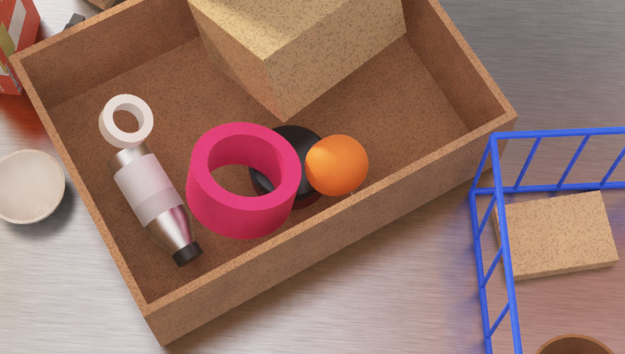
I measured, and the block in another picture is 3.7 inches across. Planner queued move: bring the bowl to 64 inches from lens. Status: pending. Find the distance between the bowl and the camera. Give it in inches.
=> Approx. 44.4 inches
